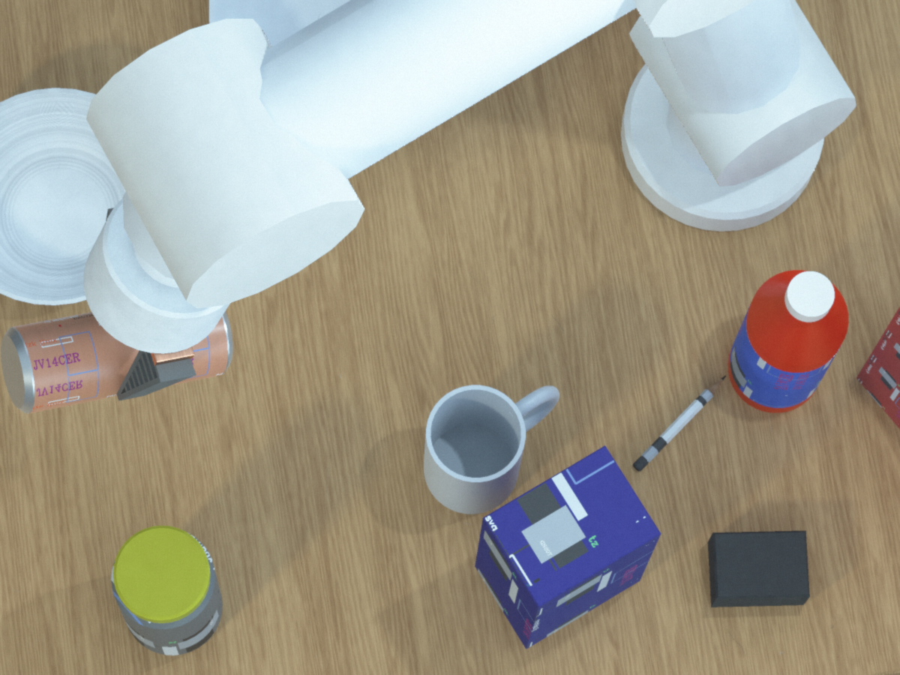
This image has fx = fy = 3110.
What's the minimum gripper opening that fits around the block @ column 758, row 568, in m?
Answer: 0.07
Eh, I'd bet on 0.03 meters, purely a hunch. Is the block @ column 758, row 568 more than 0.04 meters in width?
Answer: yes
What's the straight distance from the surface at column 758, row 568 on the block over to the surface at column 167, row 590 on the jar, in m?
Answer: 0.4
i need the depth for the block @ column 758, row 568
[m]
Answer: 2.08
